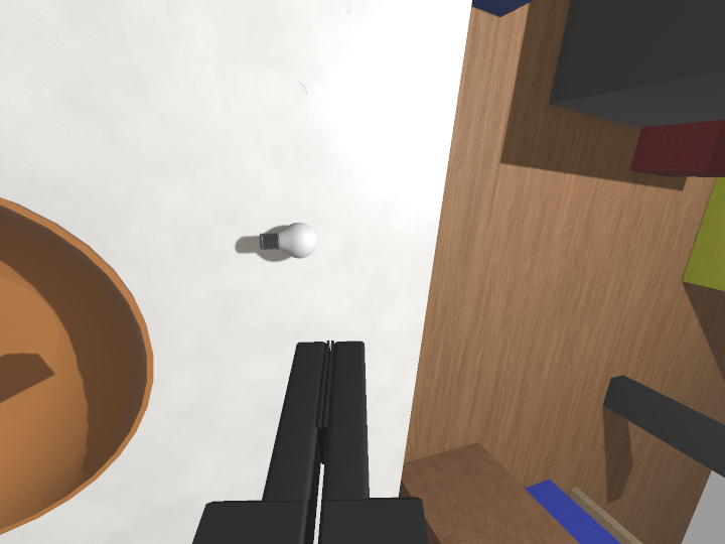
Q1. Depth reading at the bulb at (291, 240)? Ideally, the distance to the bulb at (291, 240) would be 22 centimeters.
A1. 23.7 centimeters

